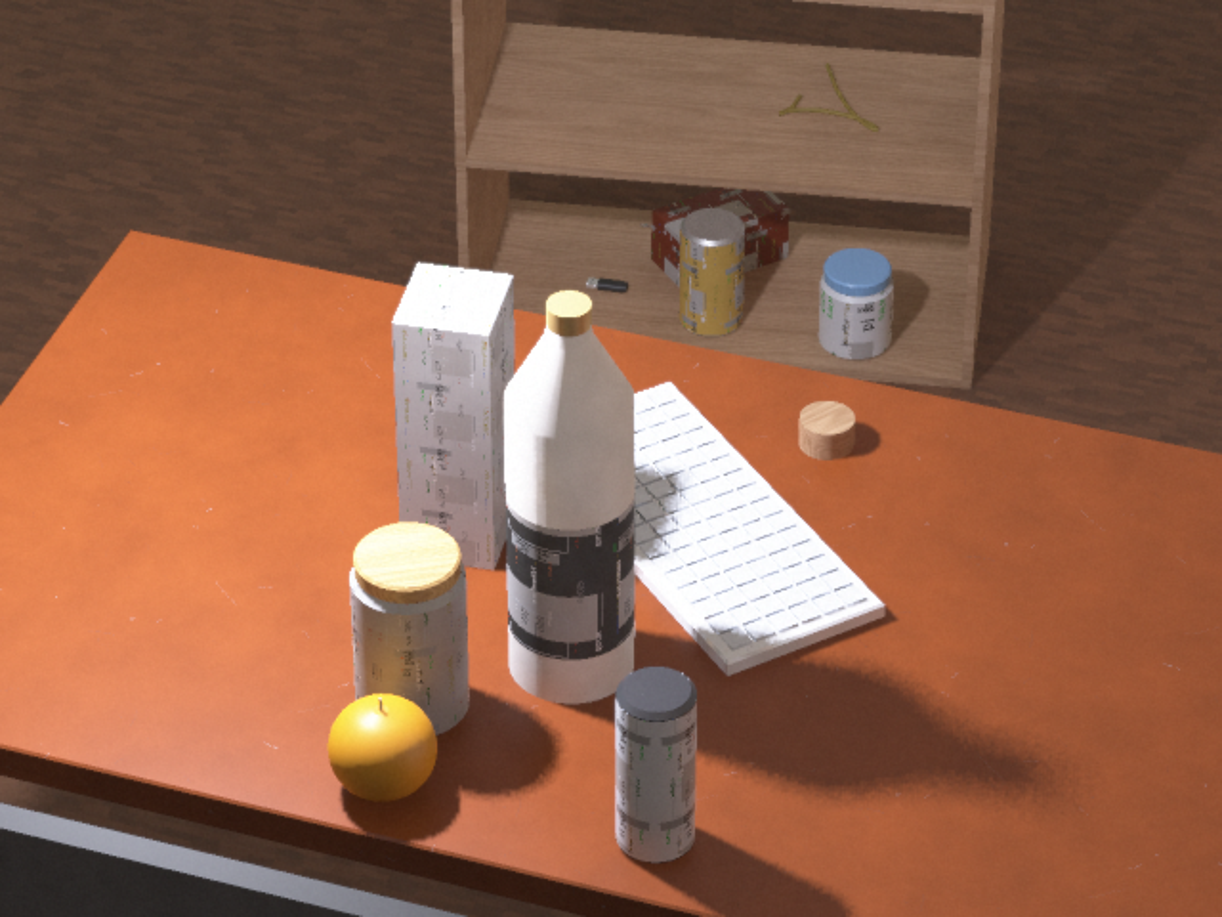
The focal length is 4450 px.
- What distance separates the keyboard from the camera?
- 3.19 m
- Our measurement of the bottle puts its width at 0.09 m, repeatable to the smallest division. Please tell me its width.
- 0.09 m
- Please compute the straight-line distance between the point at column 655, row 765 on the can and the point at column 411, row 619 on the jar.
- 0.21 m
